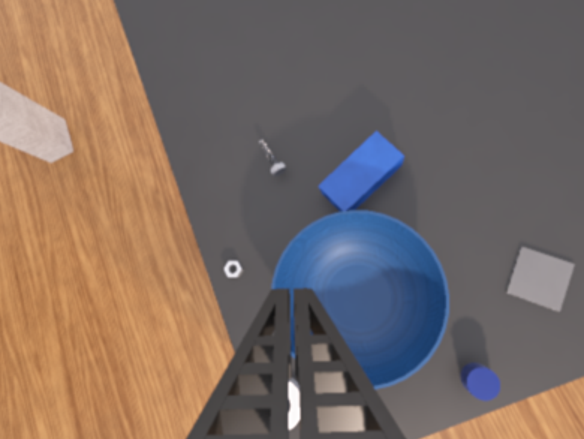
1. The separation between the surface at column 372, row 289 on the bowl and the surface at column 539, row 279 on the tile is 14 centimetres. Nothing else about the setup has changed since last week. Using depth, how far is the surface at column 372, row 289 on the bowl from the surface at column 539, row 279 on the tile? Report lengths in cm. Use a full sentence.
The direct distance between the surface at column 372, row 289 on the bowl and the surface at column 539, row 279 on the tile works out to 14 centimetres.
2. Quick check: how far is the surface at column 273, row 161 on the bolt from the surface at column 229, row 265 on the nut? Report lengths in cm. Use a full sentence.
The distance from the surface at column 273, row 161 on the bolt to the surface at column 229, row 265 on the nut is 11.2 centimetres.
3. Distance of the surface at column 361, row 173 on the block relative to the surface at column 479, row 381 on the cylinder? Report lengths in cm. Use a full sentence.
Taking depth into account, the surface at column 479, row 381 on the cylinder and the surface at column 361, row 173 on the block are 19.5 centimetres apart.
